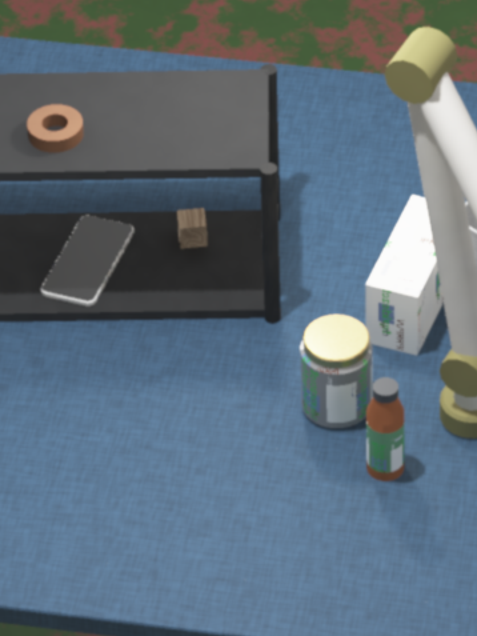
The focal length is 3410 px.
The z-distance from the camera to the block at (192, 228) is 4.3 meters.
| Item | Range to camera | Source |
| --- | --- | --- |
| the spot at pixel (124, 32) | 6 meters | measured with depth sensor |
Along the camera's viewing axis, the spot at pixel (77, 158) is 4.1 meters out.
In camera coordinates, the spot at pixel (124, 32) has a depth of 6 meters.
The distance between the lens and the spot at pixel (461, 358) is 4 meters.
